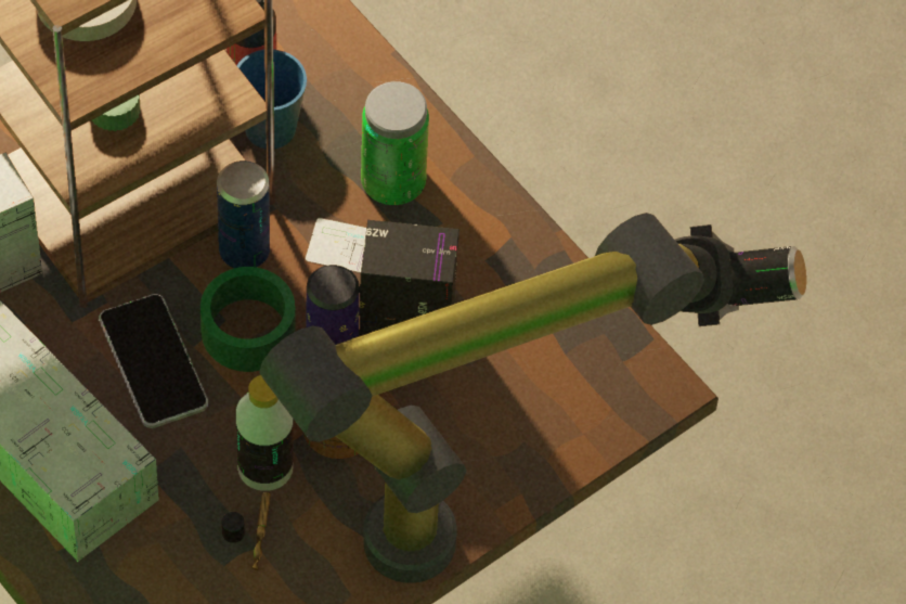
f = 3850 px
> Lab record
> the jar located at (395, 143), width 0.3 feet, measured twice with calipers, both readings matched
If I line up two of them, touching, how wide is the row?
0.6 feet
